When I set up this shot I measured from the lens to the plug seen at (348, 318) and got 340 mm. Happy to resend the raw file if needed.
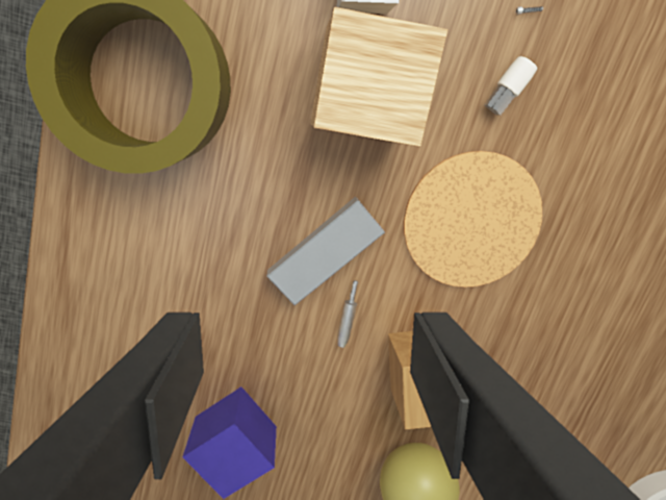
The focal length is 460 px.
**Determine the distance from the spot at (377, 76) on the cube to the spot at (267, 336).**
203 mm

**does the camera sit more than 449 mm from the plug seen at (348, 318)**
no

